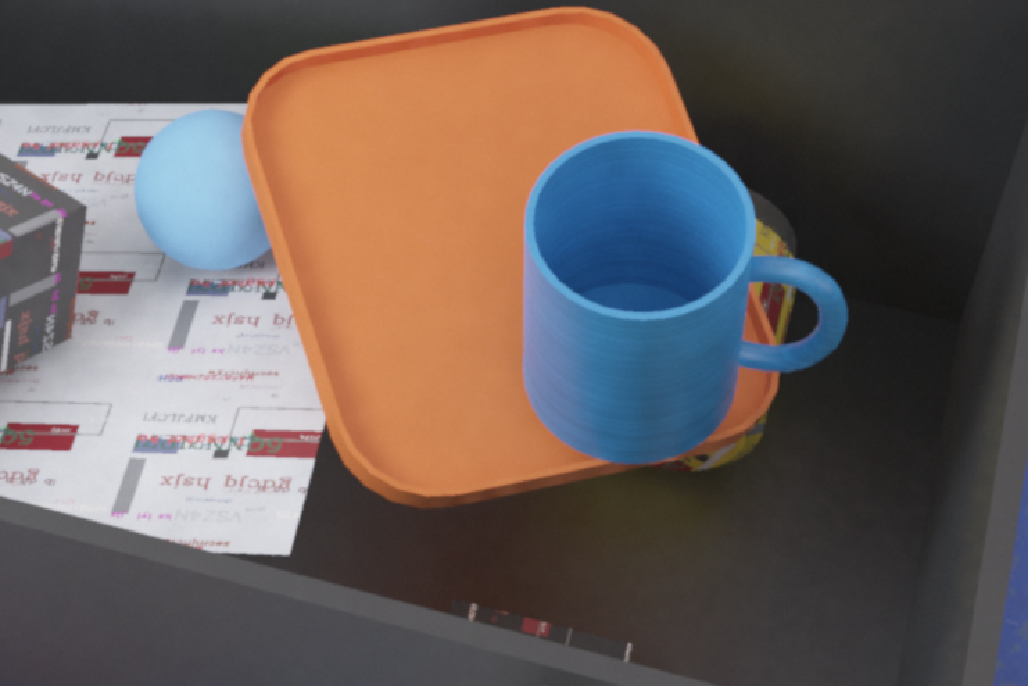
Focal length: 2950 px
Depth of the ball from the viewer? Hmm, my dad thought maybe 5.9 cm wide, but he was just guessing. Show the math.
Actual span ≈ 5.0 cm
Endpoints: (136, 206), (250, 182)
Span in the image = √((250 - 136)² + (206 - 182)²) = 116 px
Distance = focal length · actual span / span in the image = 2950 · 5.0 / 116 = 127.2 cm
